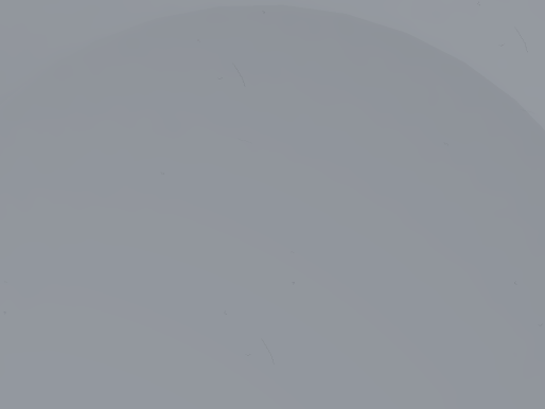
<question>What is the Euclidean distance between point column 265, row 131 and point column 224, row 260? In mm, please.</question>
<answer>about 25 millimeters</answer>
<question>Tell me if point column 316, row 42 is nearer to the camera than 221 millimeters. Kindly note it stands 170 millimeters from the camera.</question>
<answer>yes</answer>
